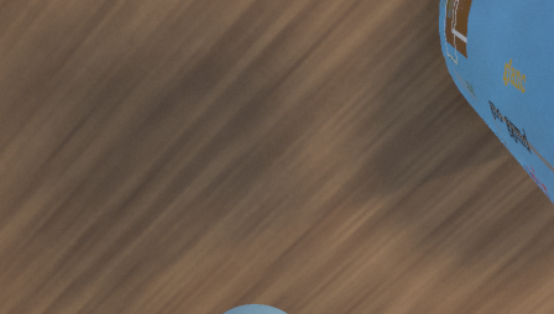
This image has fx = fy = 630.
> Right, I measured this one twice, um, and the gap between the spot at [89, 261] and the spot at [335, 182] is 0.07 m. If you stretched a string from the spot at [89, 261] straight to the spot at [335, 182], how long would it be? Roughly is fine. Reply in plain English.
Straight-line distance, the spot at [89, 261] to the spot at [335, 182]: 0.07 m.
